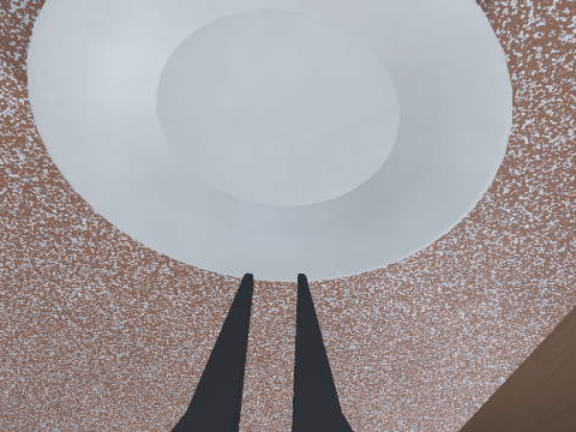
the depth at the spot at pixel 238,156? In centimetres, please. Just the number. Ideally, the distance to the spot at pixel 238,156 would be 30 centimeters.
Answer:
20.2
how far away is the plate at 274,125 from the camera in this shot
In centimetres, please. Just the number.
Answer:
18.8
